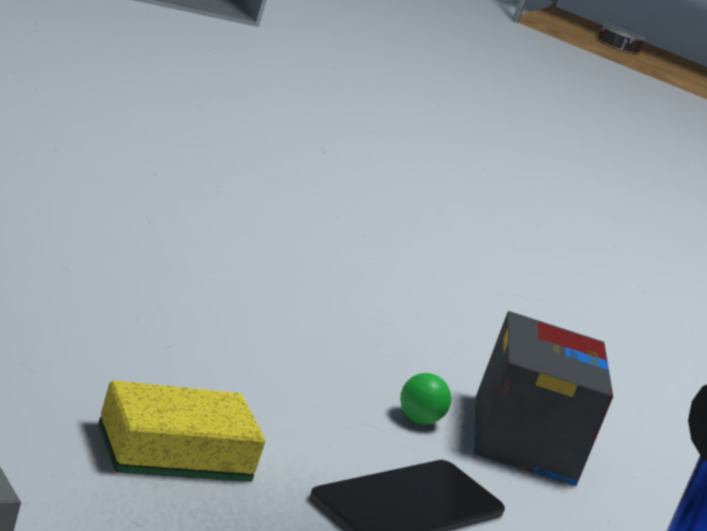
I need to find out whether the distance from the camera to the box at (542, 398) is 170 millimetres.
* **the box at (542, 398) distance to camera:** 1137 millimetres
